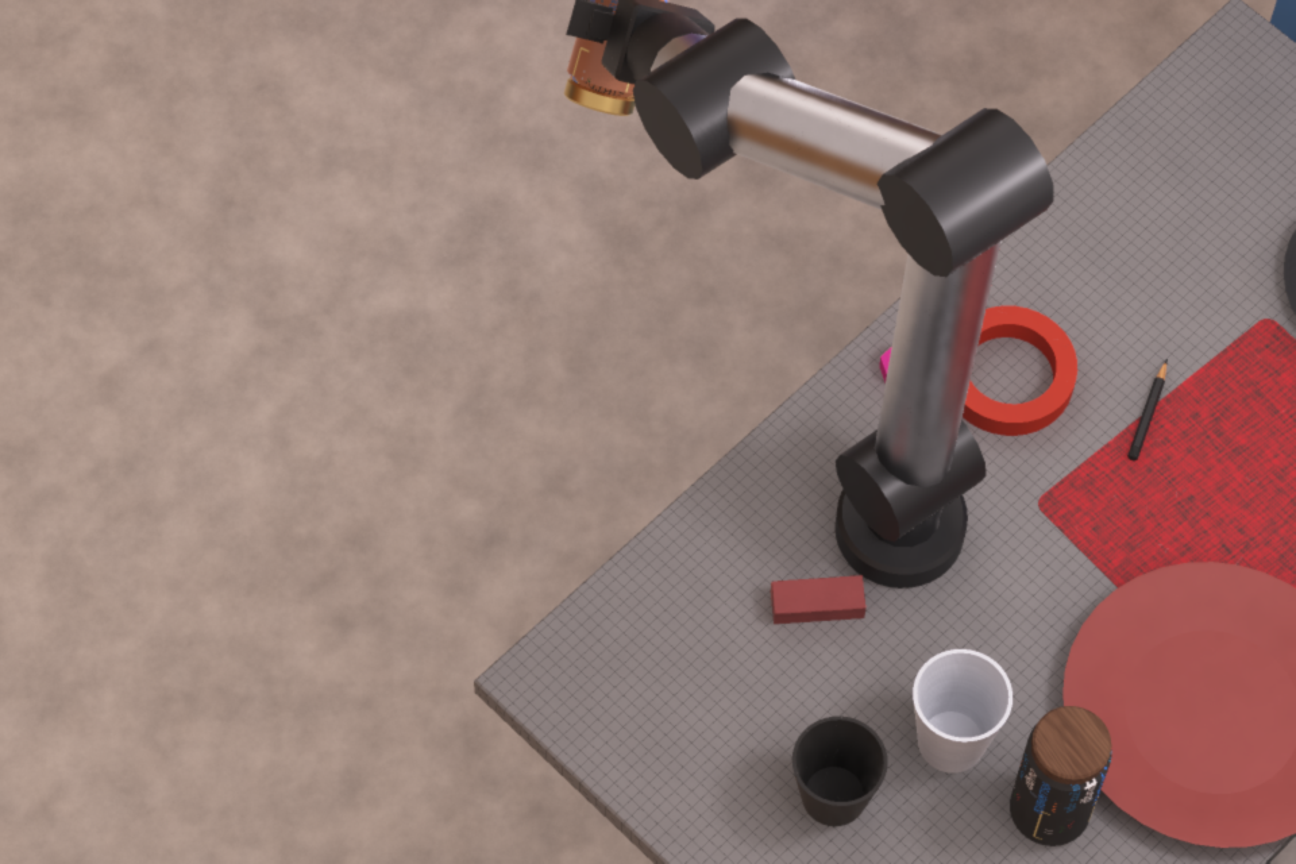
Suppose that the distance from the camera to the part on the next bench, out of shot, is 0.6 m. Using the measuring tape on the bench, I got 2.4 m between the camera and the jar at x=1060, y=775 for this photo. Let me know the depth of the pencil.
2.68 m
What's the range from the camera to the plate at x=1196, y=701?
2.58 m
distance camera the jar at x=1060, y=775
2.4 m
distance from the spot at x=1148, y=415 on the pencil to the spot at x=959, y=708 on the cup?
0.31 m
